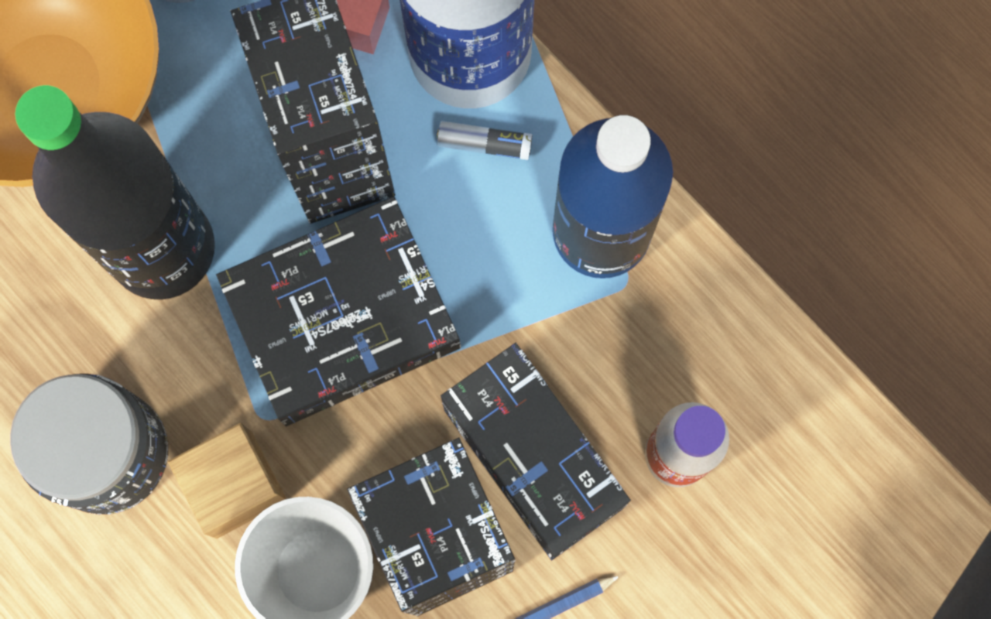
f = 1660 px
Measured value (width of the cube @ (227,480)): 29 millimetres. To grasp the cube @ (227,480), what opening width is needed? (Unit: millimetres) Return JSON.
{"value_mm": 29}
